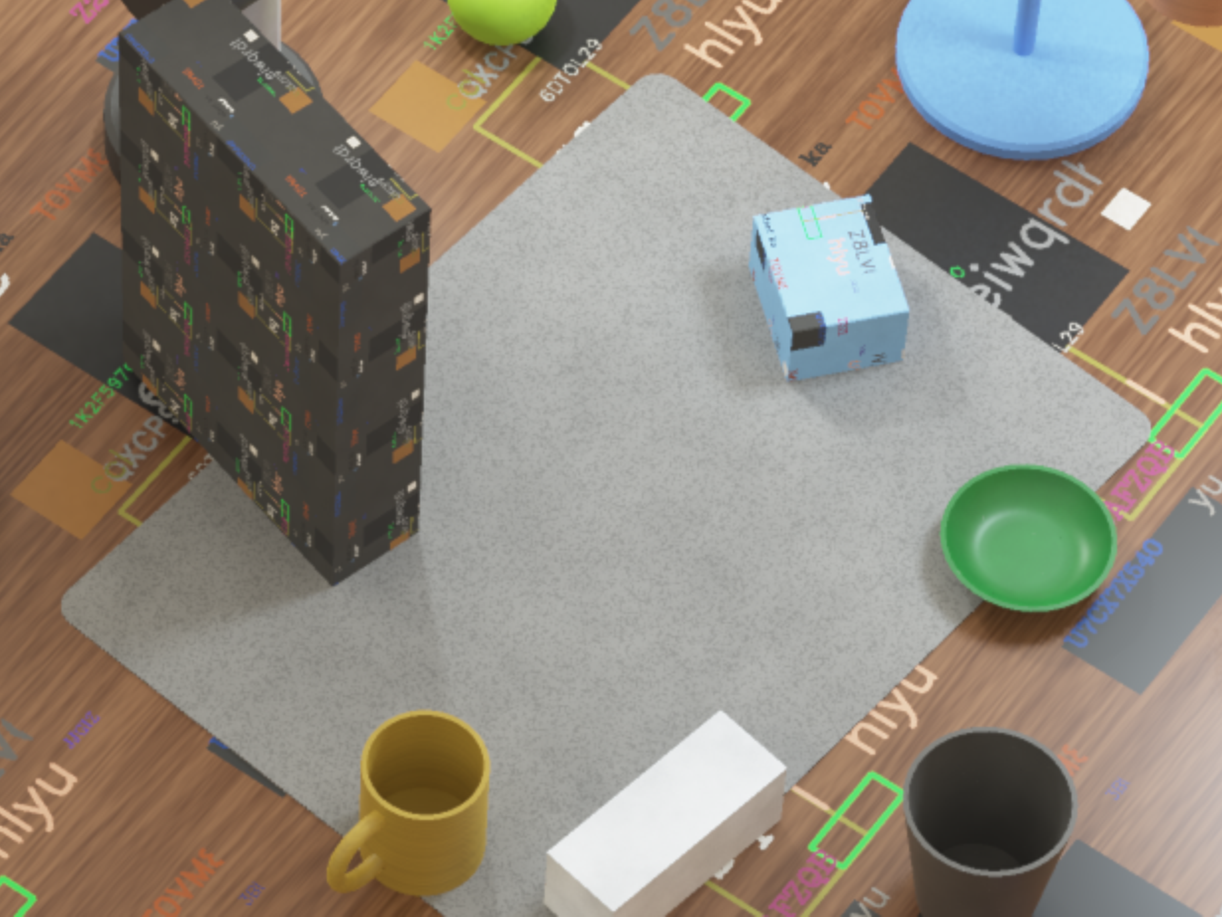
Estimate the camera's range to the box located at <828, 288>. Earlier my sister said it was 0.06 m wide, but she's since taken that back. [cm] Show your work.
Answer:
Actual size: about 7.5 cm
Opposite edges: (761, 300), (896, 275)
Size in pixels = sqrt((896 - 761)^2 + (300 - 275)^2) = 137 px
Focal length: about 7590 px
Distance = focal length * actual size / size in pixels = 7590 * 7.5 / 137 = 415.5 cm
